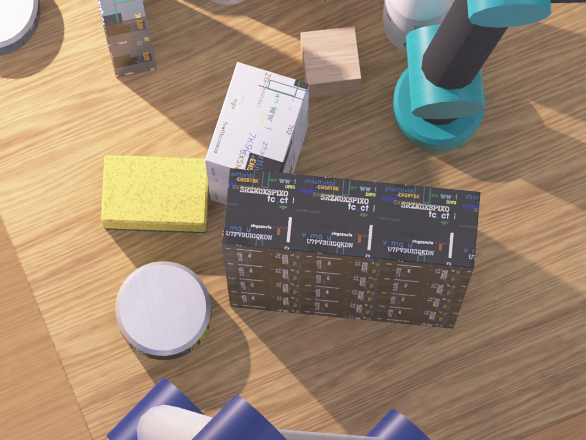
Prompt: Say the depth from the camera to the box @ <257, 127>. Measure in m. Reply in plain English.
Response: Roughly 2.36 m from the viewpoint.

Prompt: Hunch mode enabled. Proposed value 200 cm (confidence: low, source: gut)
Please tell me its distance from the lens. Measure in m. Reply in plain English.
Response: Roughly 2.36 m from the viewpoint.

